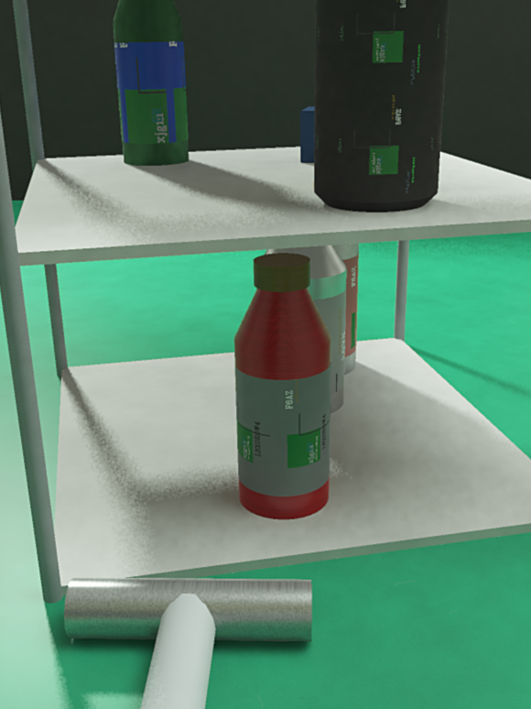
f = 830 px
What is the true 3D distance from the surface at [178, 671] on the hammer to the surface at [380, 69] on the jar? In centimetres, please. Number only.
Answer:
27.6
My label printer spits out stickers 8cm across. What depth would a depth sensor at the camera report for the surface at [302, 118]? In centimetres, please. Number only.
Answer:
56.6
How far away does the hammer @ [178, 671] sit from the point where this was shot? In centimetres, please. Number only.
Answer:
32.3
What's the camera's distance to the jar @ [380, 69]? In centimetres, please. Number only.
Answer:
38.3
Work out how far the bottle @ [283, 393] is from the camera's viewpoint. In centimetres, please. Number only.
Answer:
43.4
